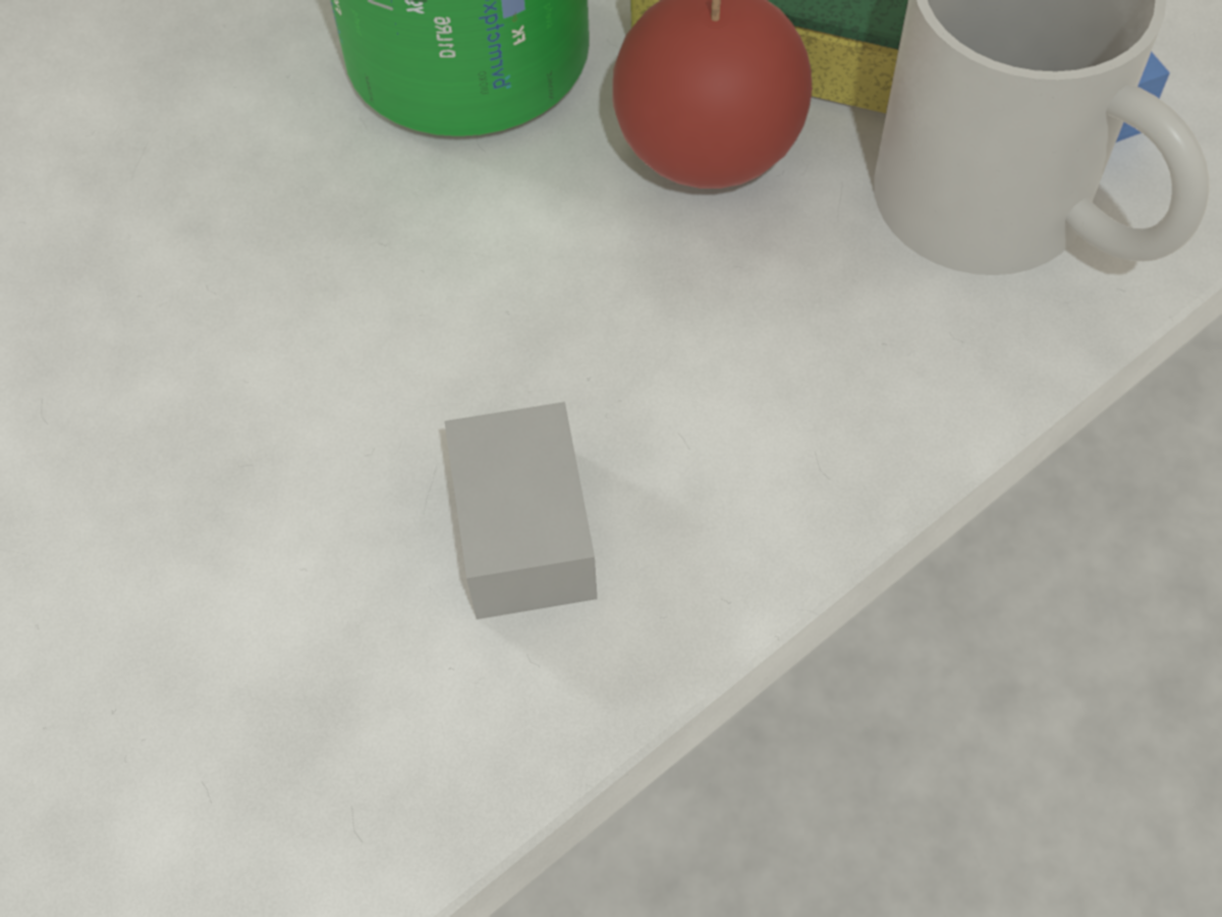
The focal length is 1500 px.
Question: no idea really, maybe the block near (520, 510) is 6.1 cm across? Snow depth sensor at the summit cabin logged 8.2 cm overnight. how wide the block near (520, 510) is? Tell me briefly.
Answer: Roughly 3.4 cm.

